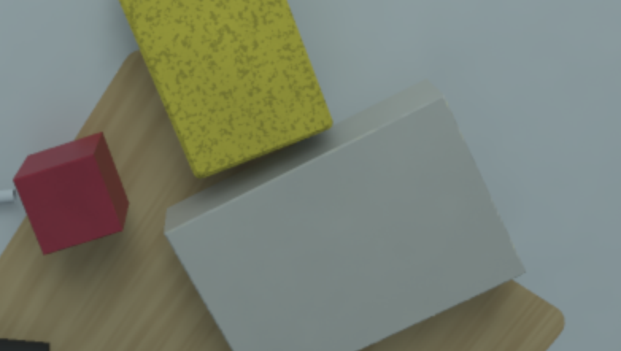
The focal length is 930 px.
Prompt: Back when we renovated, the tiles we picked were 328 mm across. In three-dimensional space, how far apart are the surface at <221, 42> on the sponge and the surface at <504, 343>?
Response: That's roughly 200 mm.

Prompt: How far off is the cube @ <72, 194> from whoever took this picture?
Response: Close to 362 mm.

